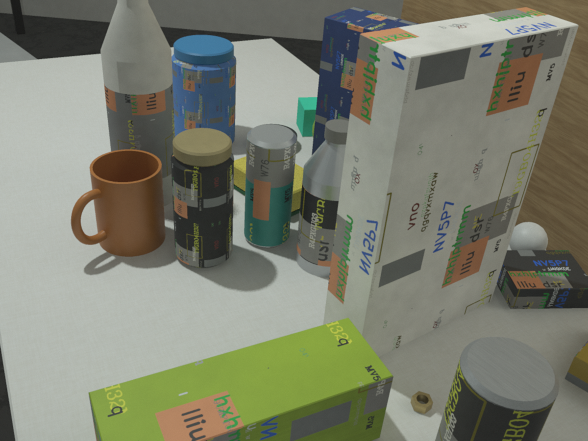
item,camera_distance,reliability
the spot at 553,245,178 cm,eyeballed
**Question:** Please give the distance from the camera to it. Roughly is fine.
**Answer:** around 119 cm

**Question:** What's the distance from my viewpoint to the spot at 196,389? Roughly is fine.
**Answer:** around 46 cm

